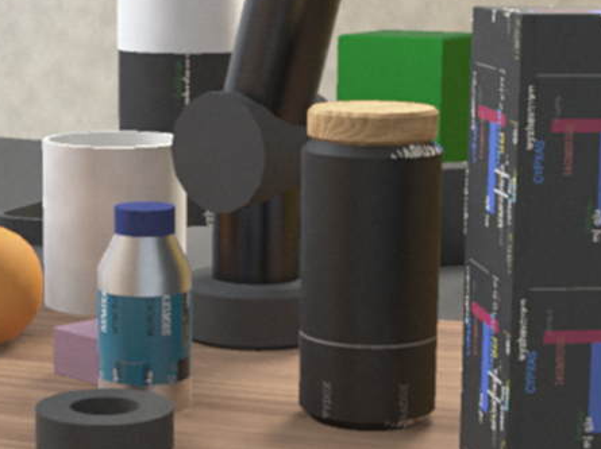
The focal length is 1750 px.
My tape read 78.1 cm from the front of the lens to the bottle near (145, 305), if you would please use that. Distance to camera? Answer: 78.1 cm
